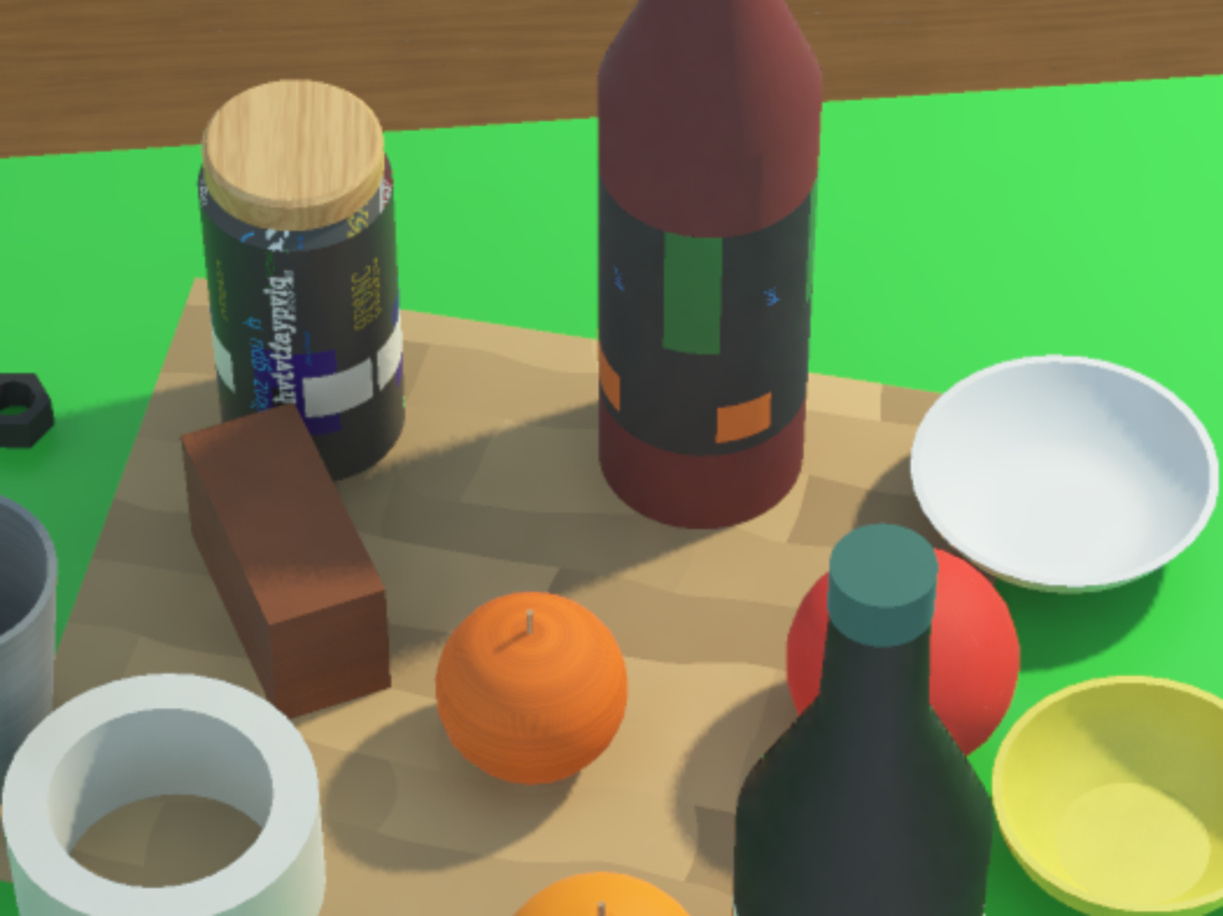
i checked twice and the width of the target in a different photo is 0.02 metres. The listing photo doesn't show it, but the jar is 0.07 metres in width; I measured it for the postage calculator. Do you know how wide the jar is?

0.07 metres

